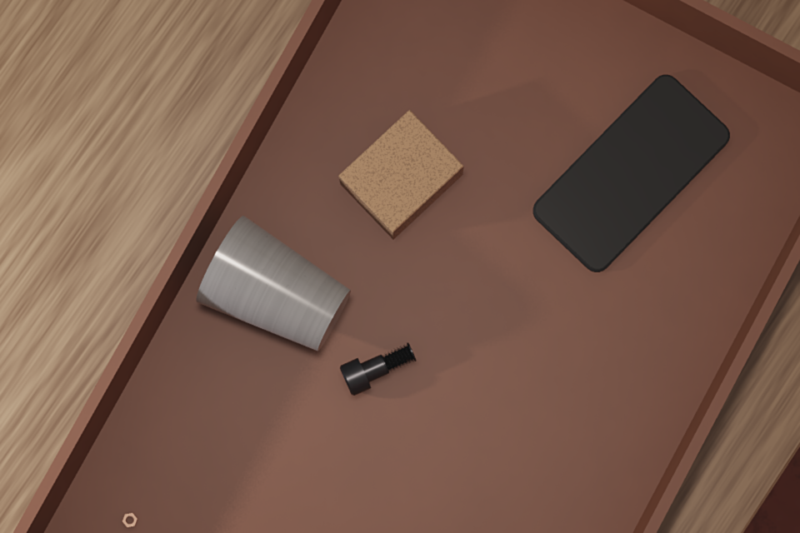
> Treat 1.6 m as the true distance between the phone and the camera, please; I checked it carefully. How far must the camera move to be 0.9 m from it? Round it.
Going by the figure you gave, it's 0.7 m.
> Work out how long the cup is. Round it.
The true length of the cup, not its pixel size, is 0.1 m.
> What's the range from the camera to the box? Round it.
The range from the camera to the box is 1.6 m.
